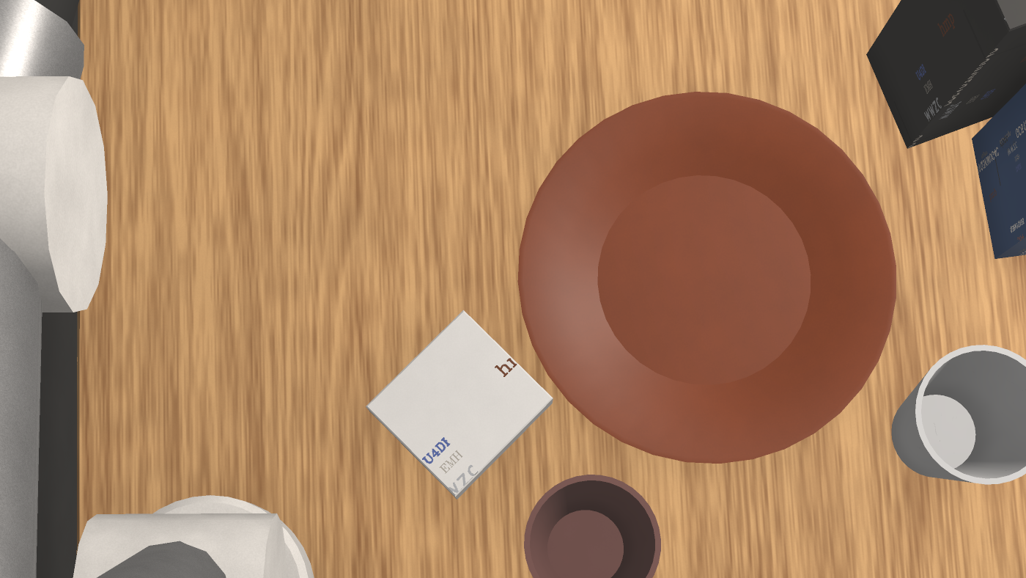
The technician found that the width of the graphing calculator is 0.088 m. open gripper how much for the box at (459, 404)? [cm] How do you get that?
Distance from the camera ≈ 92.7 cm
Edge pixels: (411, 453), (509, 355)
Size in the image = √((509 − 411)² + (453 − 355)²) = 139 px
Focal length ≈ 1660 px
Real size = distance from the camera × size in the image / focal length = 92.7 × 139 / 1660 = 7.8 cm
